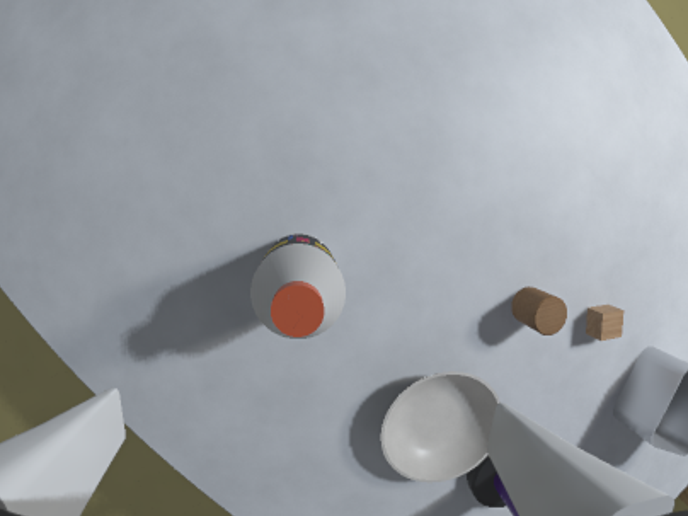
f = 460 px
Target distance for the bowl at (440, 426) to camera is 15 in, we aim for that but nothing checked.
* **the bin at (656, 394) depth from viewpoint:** 16 in
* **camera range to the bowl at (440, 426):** 17 in
